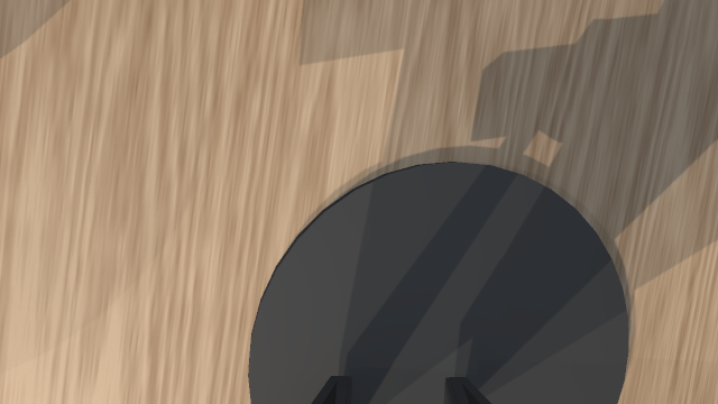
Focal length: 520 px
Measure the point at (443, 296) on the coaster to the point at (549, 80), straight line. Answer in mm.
60mm
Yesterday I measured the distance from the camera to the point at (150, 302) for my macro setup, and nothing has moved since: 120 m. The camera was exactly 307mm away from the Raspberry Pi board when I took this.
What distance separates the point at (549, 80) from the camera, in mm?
131mm
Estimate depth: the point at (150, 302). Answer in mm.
It looks closer to 118mm, so I'd double-check that 120 m.
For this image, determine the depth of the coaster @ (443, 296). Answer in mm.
127mm
